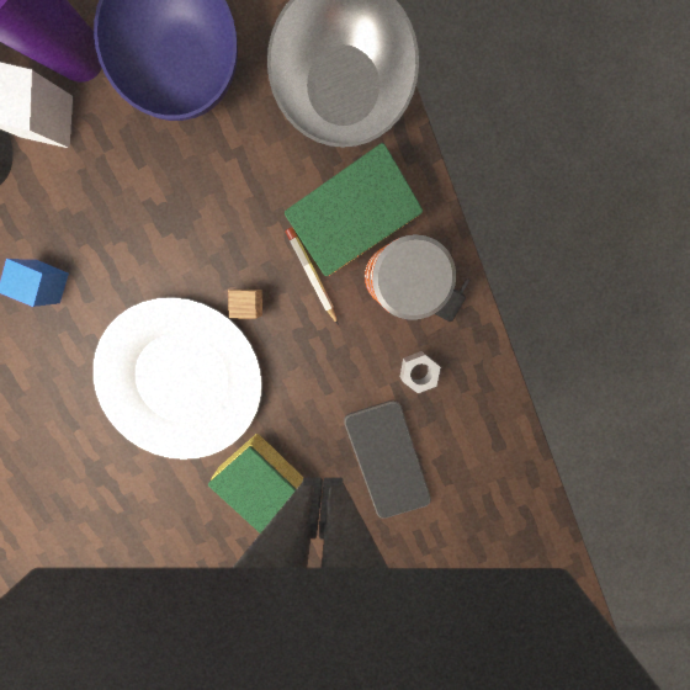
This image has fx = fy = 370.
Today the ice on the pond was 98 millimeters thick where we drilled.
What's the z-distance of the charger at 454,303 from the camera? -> 389 millimeters.
